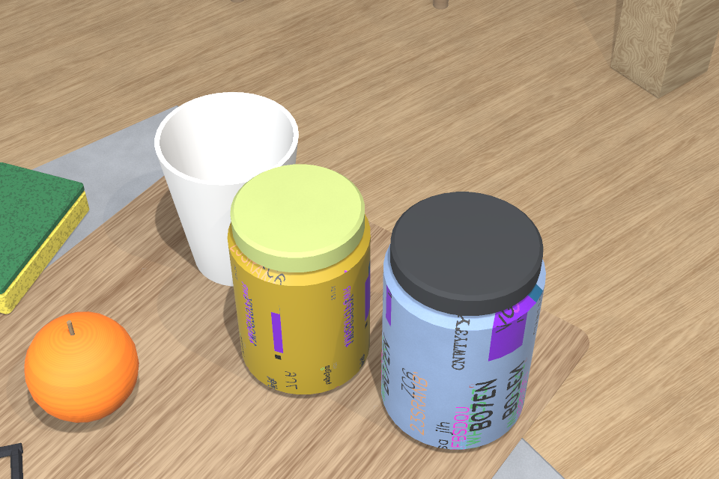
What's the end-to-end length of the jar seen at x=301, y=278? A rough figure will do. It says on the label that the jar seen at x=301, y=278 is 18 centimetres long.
18 centimetres

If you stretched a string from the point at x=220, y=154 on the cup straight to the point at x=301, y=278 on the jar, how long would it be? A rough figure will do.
Approximately 22 centimetres

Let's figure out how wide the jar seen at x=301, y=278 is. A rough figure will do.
Approximately 10 centimetres

